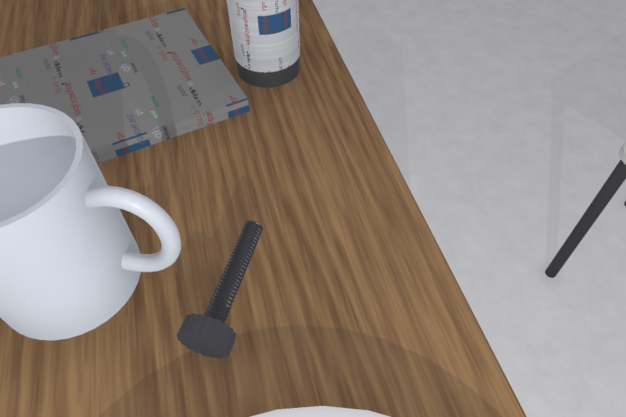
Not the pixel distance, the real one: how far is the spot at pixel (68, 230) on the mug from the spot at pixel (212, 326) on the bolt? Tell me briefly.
~82 mm
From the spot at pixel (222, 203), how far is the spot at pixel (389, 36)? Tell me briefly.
About 1876 mm apart.
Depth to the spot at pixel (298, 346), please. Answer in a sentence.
It's 273 mm away.
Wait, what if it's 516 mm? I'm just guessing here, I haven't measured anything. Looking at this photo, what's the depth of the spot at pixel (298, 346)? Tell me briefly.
Roughly 273 mm.
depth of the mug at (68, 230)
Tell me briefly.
Close to 228 mm.
